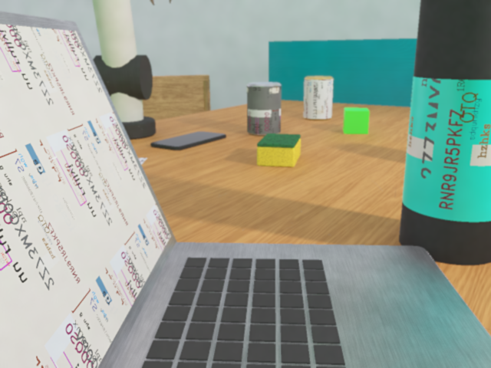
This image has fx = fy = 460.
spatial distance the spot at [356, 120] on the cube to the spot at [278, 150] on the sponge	13.5 inches
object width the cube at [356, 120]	2 inches
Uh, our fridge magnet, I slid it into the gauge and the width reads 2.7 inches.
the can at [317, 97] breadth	2.8 inches
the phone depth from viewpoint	35.6 inches
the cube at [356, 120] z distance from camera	39.1 inches
